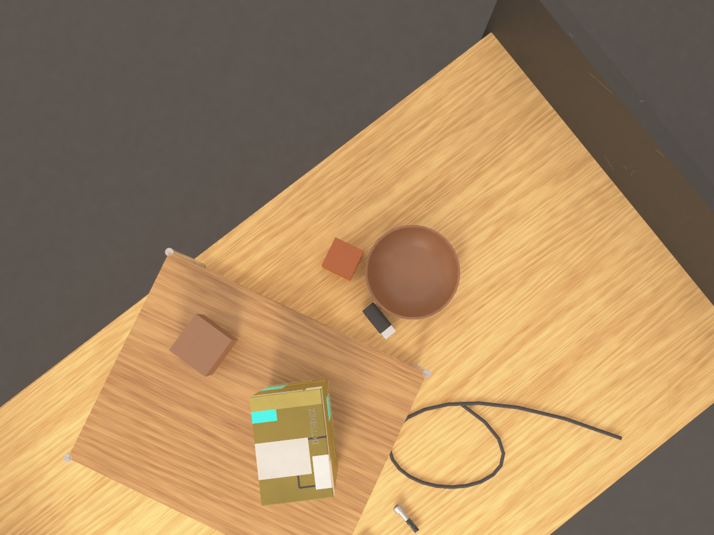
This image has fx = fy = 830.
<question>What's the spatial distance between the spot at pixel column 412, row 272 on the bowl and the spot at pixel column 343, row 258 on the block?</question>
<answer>0.1 m</answer>
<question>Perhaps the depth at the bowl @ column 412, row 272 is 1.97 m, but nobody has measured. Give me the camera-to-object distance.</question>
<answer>1.09 m</answer>
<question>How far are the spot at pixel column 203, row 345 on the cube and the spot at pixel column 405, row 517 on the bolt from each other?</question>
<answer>0.39 m</answer>
